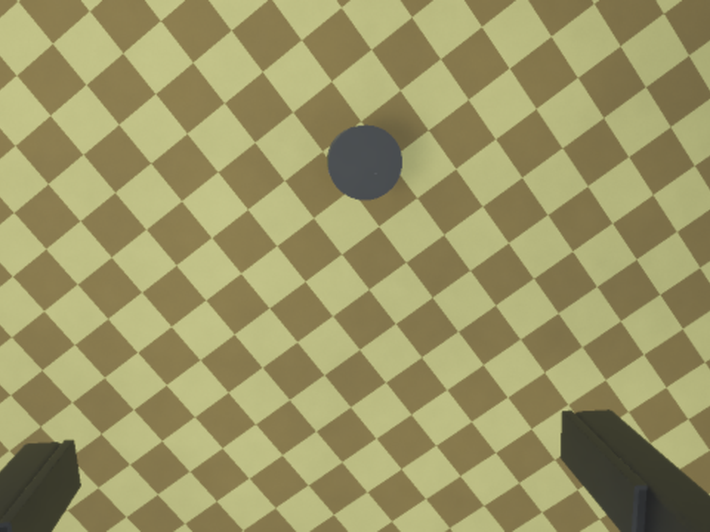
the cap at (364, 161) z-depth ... 22.2 centimetres
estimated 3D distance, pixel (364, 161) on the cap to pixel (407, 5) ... 6.4 centimetres
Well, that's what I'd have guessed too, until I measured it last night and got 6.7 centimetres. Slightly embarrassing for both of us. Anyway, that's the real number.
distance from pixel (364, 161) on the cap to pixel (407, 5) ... 6.7 centimetres
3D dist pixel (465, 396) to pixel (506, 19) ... 16.4 centimetres
